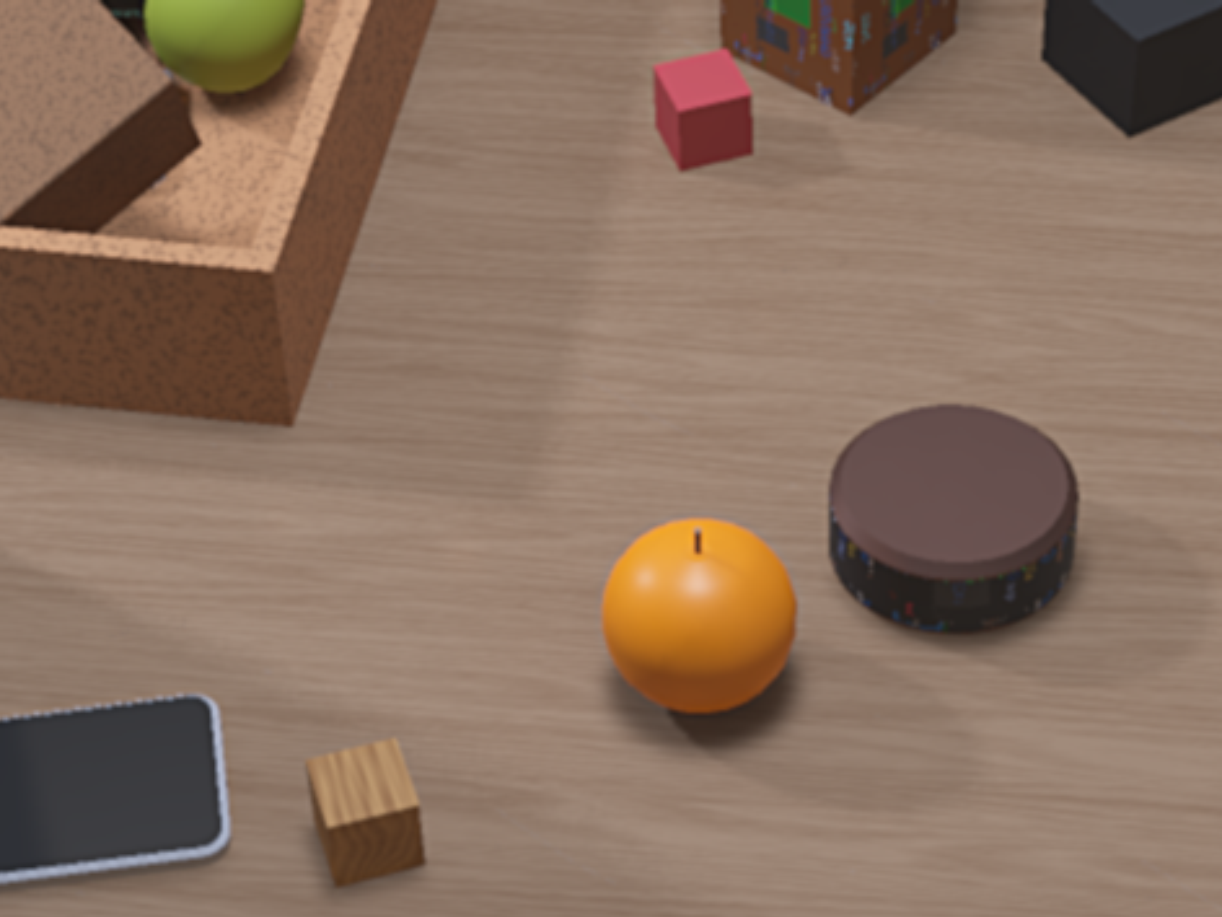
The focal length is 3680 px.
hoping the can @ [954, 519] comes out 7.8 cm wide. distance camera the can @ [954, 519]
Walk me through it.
Real span ≈ 8.3 cm
Opposite edges: (829, 519), (1075, 519)
Apparent span = 1075 - 829 = 246 px
Depth = focal length × real span / apparent span = 3680 × 8.3 / 246 = 124.2 cm
